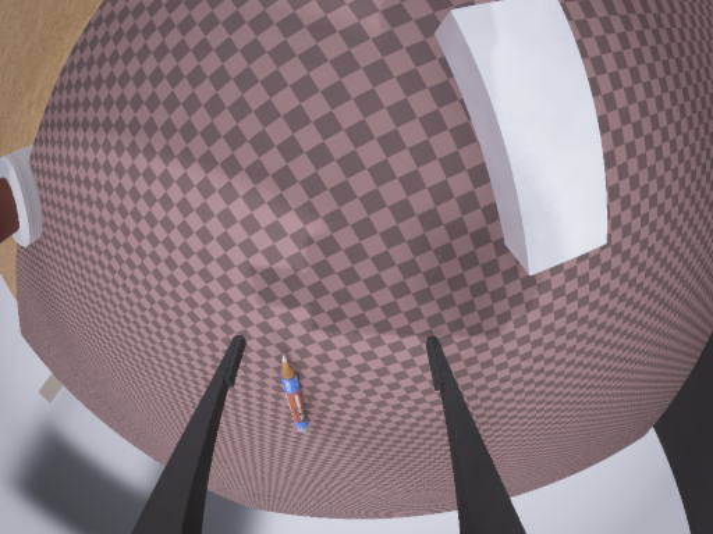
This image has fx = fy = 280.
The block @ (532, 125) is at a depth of 65 millimetres.
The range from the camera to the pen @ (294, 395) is 172 millimetres.
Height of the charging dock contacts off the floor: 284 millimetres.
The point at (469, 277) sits 125 millimetres from the camera.
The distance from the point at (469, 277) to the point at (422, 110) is 78 millimetres.
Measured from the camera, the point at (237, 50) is 80 millimetres away.
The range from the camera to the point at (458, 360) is 156 millimetres.
